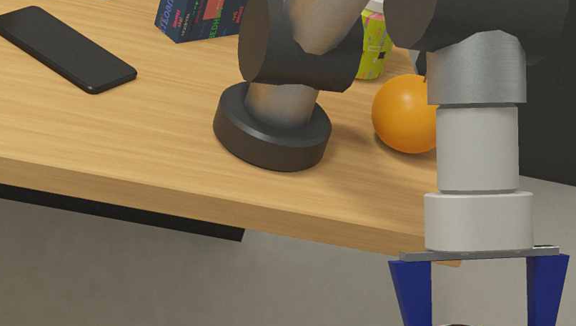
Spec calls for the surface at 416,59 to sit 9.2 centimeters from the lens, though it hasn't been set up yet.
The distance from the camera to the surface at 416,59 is 307.5 centimeters.
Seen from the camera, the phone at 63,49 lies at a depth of 130.6 centimeters.
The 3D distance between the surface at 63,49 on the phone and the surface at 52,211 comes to 95.7 centimeters.
